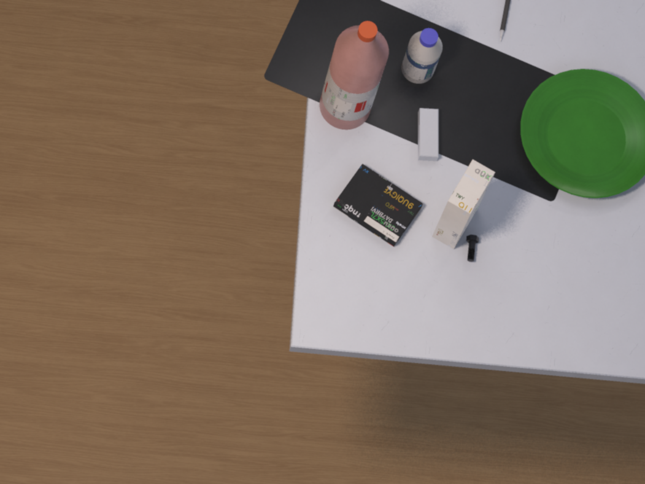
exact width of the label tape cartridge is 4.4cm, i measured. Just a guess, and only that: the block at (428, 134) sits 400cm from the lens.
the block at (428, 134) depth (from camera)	403cm.
